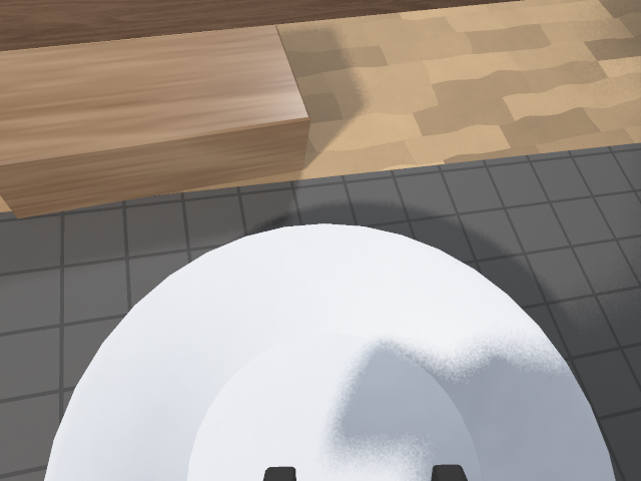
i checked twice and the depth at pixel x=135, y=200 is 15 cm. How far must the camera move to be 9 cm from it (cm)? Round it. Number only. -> 6
